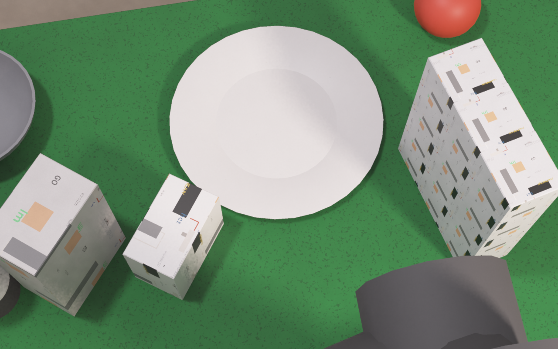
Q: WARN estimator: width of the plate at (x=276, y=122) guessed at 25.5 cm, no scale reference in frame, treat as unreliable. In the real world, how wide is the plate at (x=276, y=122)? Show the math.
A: Depth: about 93.8 cm
Edge pixels: (170, 122), (382, 122)
Size in the image = 382 - 170 = 212 px
Focal length: about 860 px
True size = depth * size in the image / focal length = 93.8 * 212 / 860 = 23.1 cm
